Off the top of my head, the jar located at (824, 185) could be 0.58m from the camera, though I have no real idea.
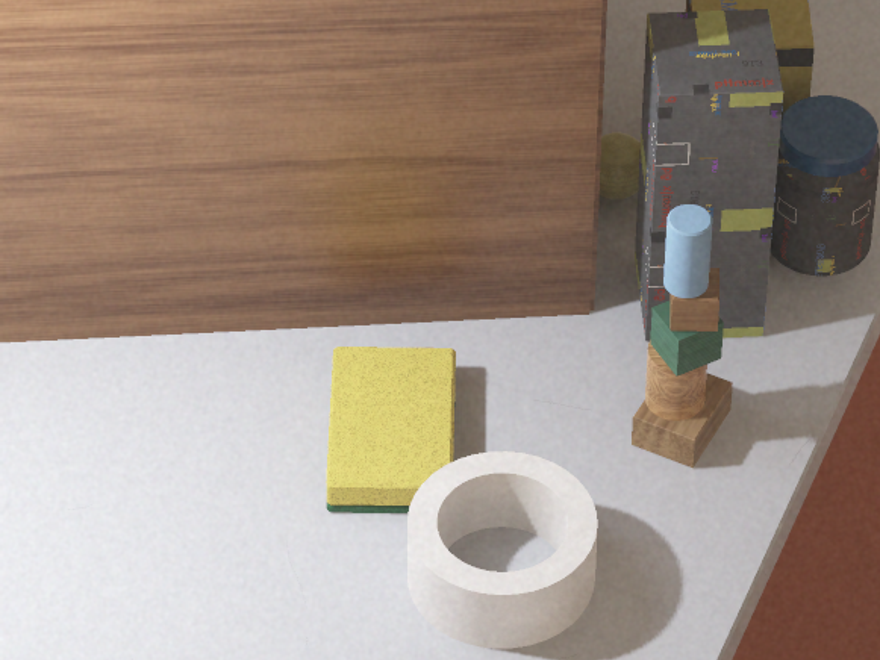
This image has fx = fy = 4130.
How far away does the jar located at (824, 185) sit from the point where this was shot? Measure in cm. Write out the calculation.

True span ≈ 11.4 cm
Edges: (819, 274), (834, 96)
Apparent span = √((834 − 819)² + (274 − 96)²) = 179 px
Distance from the camera = focal length × true span / apparent span = 4130 × 11.4 / 179 = 263.0 cm
